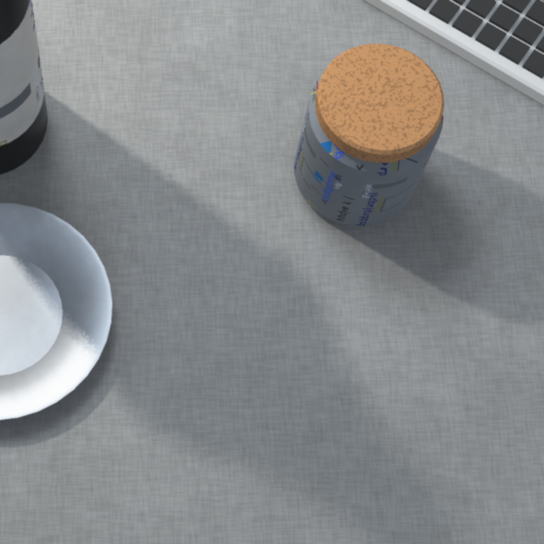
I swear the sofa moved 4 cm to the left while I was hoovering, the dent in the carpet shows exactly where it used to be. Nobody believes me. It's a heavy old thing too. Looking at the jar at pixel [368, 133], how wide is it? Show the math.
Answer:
Distance ≈ 79.1 cm
Edges: (306, 114), (430, 155)
Apparent span = √((430 - 306)² + (155 - 114)²) = 131 px
Focal length ≈ 1270 px
Actual span = distance · apparent span / focal length = 79.1 · 131 / 1270 = 8.2 cm
